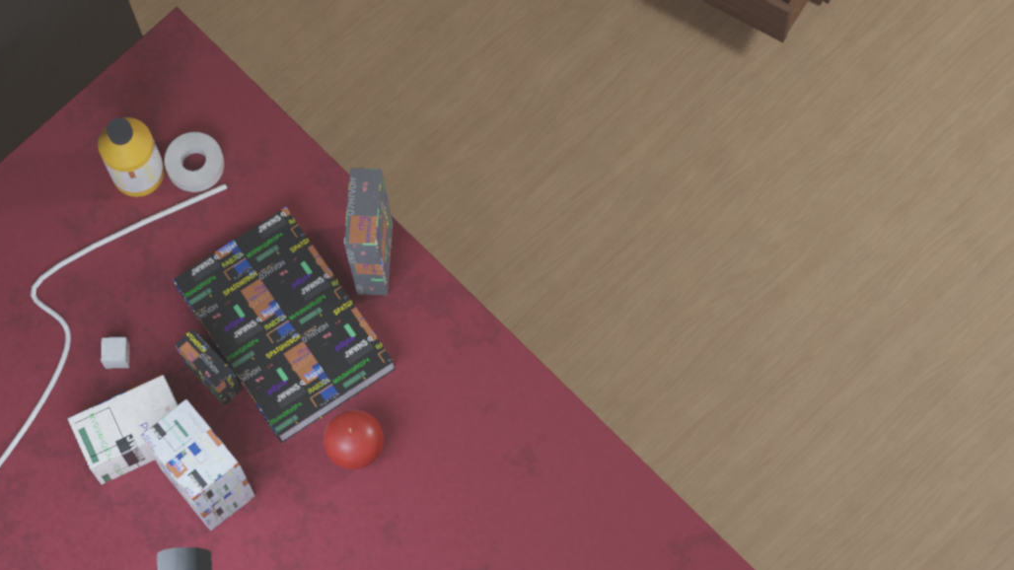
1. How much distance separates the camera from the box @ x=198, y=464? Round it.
289 cm
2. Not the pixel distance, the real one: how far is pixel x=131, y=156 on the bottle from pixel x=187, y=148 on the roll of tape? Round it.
11 cm
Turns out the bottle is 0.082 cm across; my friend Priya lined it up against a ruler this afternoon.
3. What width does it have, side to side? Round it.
Roughly 6 cm. The 0.082 cm figure must have the wrong number or unit.
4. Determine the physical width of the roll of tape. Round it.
7 cm
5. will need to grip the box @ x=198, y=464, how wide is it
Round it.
7 cm
